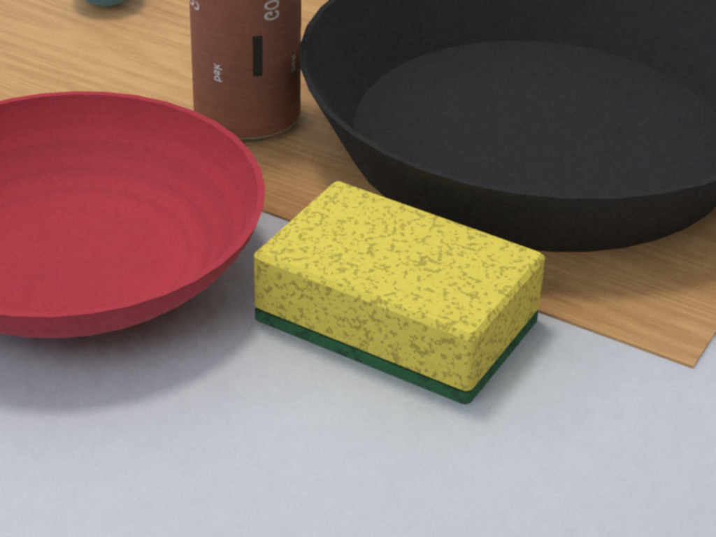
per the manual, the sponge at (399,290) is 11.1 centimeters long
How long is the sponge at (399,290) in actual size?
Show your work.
Real size = 11.1 cm (as stated)
So the length is 11.1 cm.
